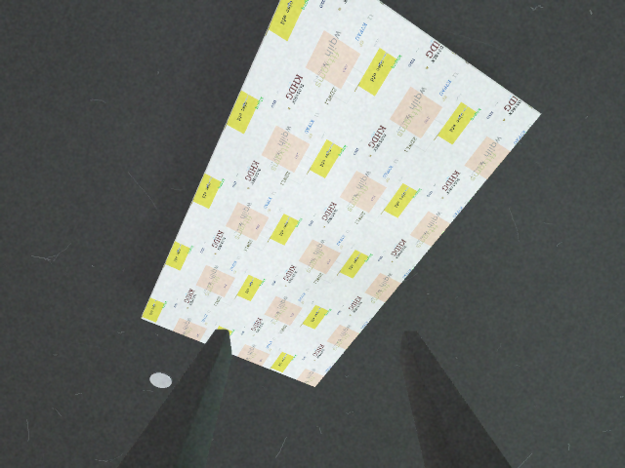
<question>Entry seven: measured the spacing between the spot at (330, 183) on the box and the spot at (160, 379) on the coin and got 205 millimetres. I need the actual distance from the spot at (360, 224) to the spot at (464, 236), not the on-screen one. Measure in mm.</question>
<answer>71 millimetres</answer>
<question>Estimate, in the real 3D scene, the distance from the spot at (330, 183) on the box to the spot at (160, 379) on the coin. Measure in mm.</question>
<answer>I'll go with the given 205 millimetres.</answer>
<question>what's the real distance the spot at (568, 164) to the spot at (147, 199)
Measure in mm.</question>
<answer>I get 231 millimetres.</answer>
